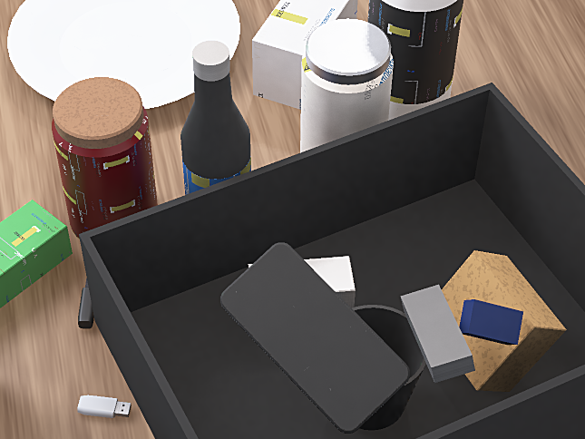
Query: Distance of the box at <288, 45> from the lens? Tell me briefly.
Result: About 126.7 cm from the camera.
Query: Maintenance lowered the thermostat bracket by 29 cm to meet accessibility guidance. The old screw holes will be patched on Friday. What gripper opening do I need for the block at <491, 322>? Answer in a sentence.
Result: I'd say 2.8 cm.
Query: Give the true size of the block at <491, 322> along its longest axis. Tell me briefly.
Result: close to 4.7 cm
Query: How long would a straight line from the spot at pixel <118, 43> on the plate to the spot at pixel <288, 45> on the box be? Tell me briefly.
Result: Roughly 21.5 cm.
